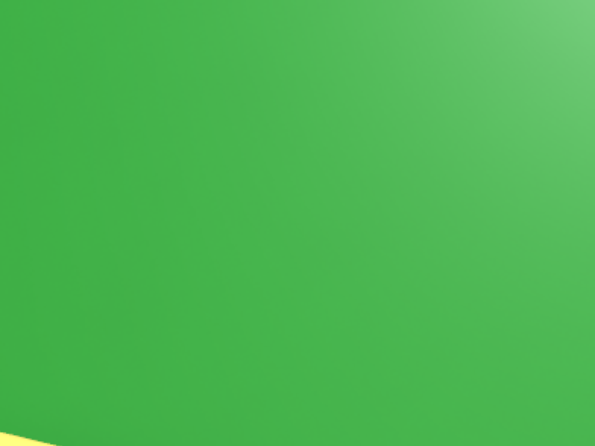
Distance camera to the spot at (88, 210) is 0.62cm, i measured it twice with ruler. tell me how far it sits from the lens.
It looks closer to 17.5cm, so I'd double-check that 0.62cm.
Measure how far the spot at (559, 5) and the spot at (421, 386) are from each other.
approx 7.3cm
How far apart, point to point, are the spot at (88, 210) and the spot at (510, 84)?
That's roughly 7.8cm.
